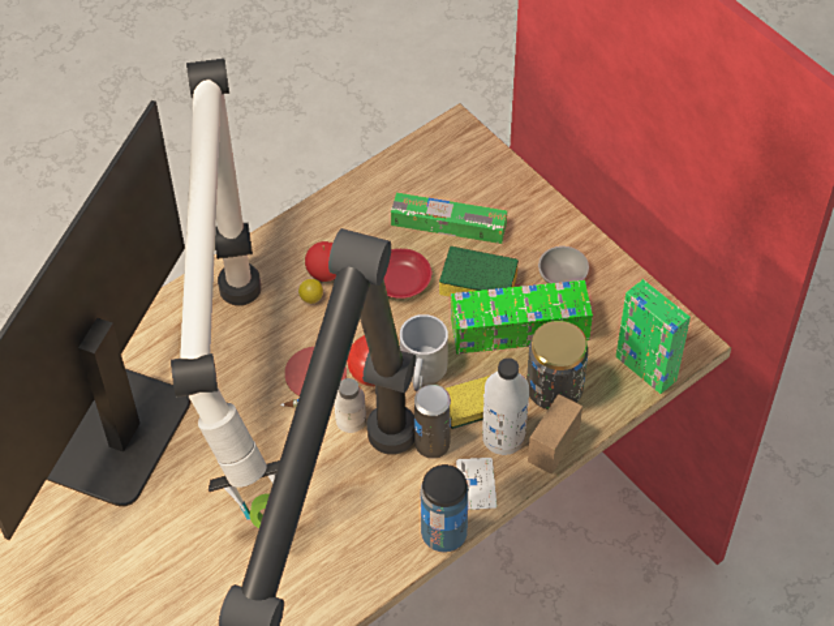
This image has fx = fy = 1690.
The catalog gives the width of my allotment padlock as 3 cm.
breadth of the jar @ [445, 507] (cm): 6
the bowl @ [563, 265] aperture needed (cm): 8
